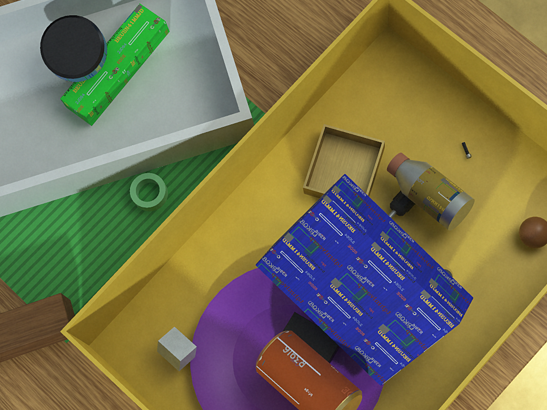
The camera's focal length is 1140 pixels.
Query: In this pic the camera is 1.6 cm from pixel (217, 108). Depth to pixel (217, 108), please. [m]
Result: Roughly 1.55 meters. The 1.6 cm figure must have the wrong number or unit.
